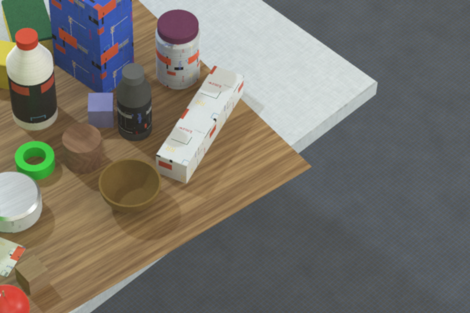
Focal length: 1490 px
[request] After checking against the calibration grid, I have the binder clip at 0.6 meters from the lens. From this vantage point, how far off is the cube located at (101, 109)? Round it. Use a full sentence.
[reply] The cube located at (101, 109) is at a depth of 2.1 meters.
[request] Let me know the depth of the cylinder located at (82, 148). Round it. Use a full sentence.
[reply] The cylinder located at (82, 148) has a depth from the camera of 2 meters.
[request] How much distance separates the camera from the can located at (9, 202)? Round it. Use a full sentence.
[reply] In camera coordinates, the can located at (9, 202) has a depth of 2 meters.
